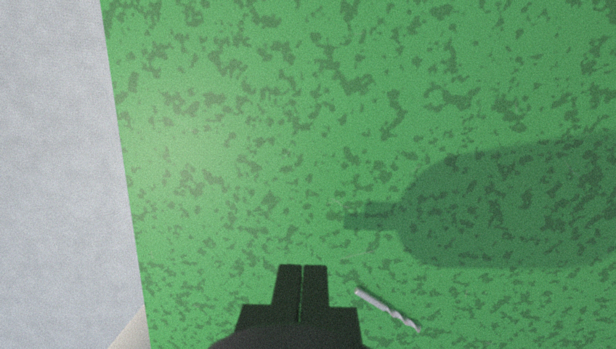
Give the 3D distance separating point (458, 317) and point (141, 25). 0.286 m
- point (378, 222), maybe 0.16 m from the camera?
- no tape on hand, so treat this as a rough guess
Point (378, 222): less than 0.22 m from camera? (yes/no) yes
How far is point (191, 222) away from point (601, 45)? 0.258 m
